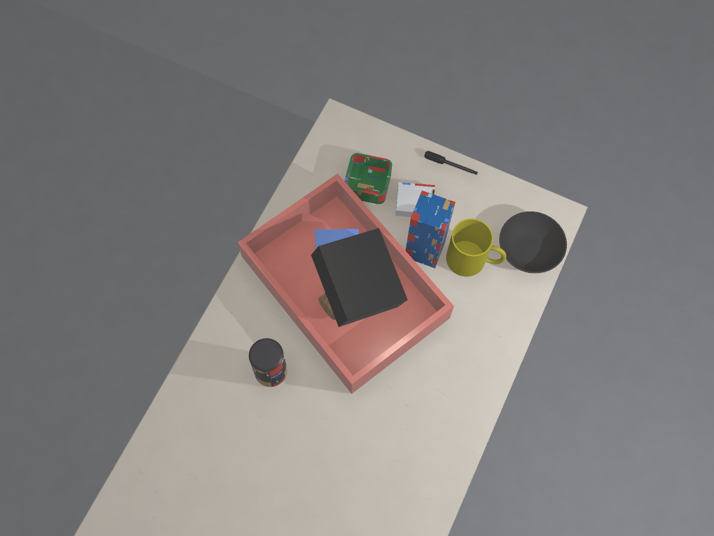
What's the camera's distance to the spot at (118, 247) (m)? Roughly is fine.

It's roughly 2.6 m from the lens.

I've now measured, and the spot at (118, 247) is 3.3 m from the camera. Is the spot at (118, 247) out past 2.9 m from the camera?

yep

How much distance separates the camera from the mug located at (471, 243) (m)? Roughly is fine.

It's 2.4 m away.

